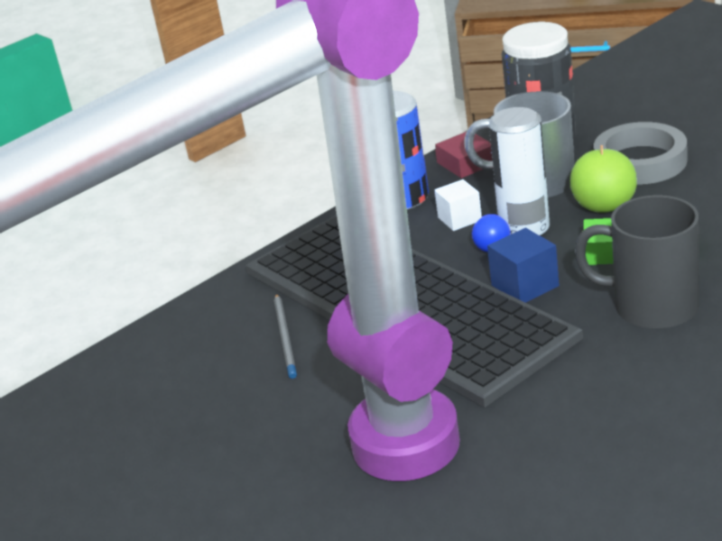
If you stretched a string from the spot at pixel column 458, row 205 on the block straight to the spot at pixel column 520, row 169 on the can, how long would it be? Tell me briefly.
Roughly 0.101 meters.
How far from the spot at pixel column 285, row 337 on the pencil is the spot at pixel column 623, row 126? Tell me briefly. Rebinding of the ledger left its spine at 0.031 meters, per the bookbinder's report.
Roughly 0.498 meters.
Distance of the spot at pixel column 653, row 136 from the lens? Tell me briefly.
That's 1.501 meters.
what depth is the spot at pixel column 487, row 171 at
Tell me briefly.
About 1.515 meters.
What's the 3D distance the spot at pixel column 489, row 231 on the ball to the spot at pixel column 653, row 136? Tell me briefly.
Roughly 0.282 meters.
